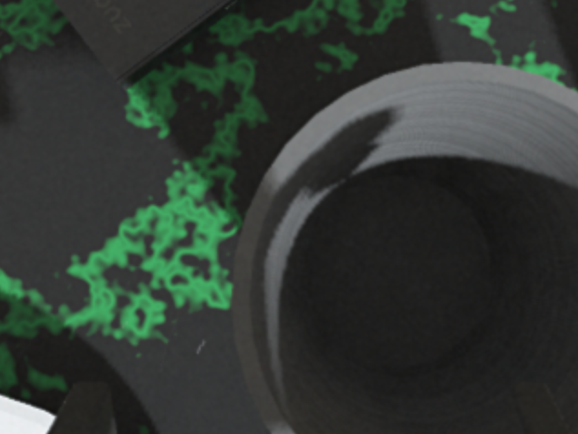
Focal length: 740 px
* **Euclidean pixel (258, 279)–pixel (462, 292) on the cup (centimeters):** 8.3
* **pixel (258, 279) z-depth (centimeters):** 12.9
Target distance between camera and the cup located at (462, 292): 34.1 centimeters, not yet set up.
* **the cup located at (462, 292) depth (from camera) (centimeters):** 19.5
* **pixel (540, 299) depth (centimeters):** 17
